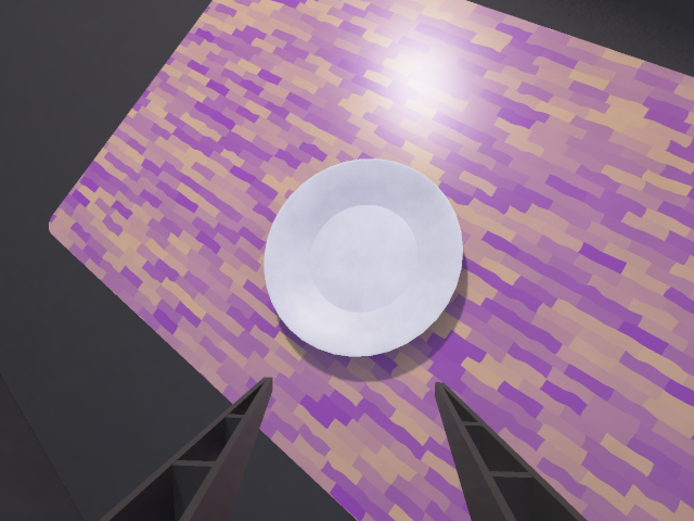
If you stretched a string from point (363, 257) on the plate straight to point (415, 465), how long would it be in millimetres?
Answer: 172 millimetres
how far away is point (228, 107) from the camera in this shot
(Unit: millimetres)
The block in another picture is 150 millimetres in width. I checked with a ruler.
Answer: 486 millimetres
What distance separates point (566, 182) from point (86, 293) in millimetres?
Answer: 484 millimetres
